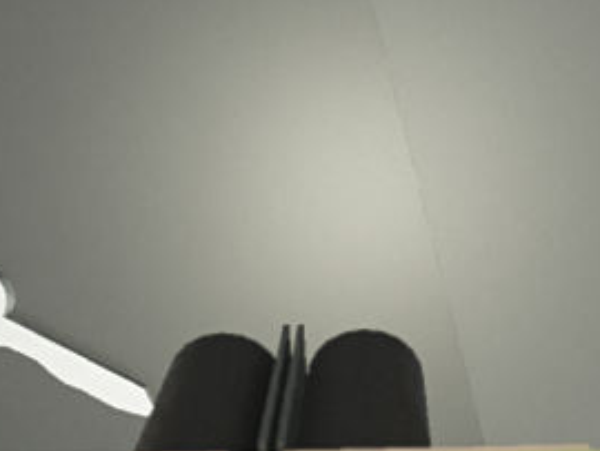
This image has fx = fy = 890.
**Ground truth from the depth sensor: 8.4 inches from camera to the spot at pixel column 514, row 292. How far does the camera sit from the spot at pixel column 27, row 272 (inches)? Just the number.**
9

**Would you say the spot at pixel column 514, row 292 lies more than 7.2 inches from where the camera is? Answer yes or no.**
yes

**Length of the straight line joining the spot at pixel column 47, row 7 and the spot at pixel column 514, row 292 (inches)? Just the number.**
5.2

